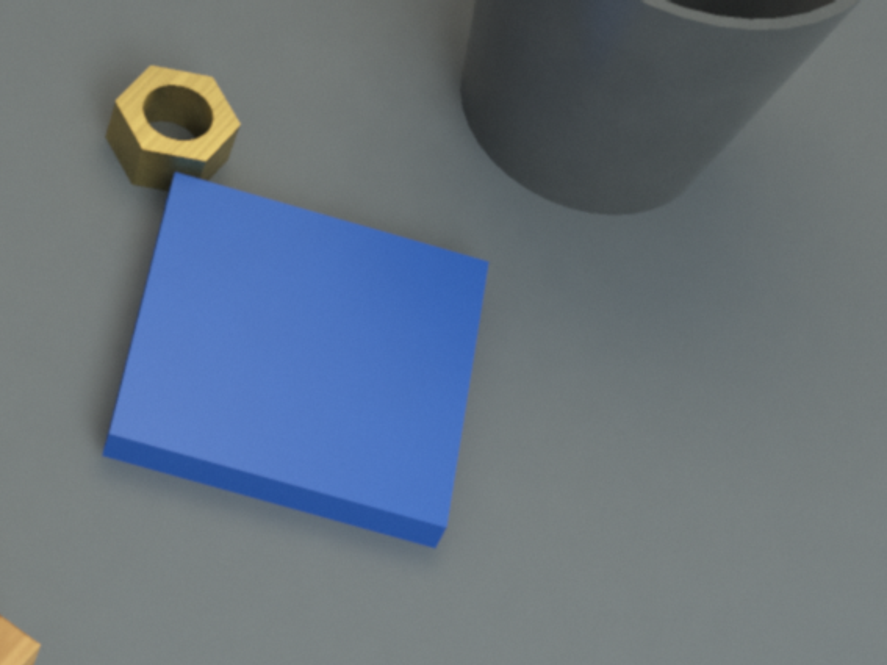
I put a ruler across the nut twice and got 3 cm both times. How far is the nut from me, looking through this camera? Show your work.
Physical span = 3.0 cm (your figure)
Opposite edges: (110, 119), (233, 142)
Span in the image = sqrt((233 - 110)^2 + (142 - 119)^2) = 125 px
Focal length: about 2850 px
Distance from the camera = focal length * physical span / span in the image = 2850 * 3.0 / 125 = 68.4 cm
